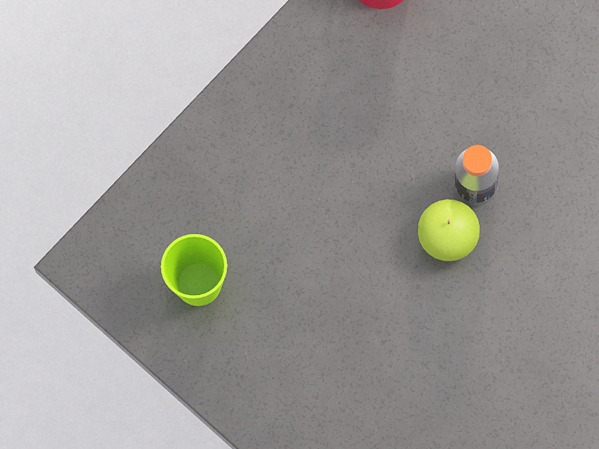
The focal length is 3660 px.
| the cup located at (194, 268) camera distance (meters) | 3.84 |
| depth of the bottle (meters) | 3.77 |
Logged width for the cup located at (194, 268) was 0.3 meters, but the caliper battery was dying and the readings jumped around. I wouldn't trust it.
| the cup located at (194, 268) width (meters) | 0.07 |
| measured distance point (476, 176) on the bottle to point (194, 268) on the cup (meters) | 0.32 |
